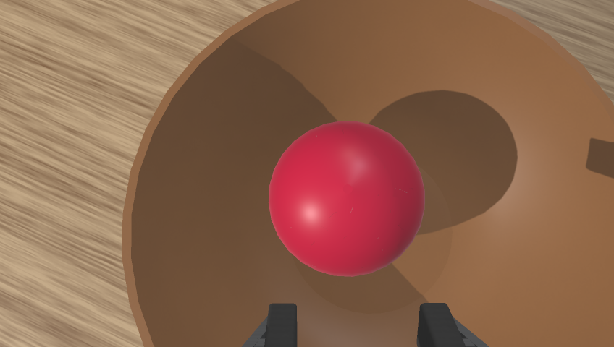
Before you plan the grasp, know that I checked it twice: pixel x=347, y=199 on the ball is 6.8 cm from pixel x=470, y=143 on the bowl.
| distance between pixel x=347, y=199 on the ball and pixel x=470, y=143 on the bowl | 6.8 cm. |
